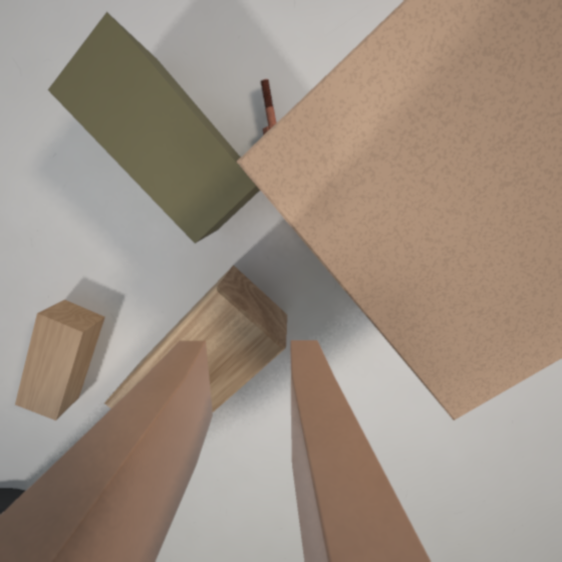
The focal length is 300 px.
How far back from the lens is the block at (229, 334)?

0.159 m

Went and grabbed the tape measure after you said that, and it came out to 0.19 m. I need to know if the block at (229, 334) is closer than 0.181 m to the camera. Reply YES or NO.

NO

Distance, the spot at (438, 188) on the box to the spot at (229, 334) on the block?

0.139 m

